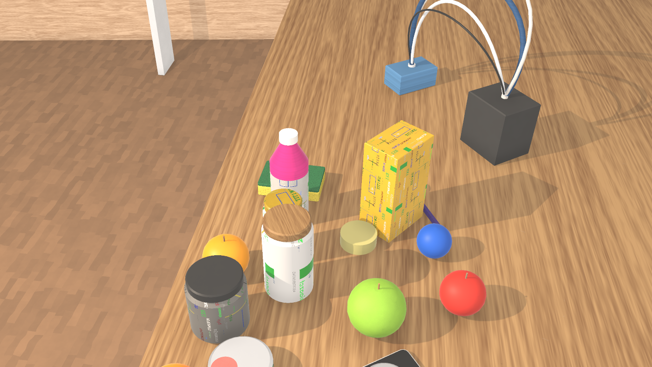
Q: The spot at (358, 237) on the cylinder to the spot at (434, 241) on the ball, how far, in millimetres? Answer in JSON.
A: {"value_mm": 124}
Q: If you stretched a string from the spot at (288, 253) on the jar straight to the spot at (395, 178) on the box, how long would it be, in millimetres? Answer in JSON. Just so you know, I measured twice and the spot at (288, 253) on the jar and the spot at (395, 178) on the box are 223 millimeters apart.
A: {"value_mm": 223}
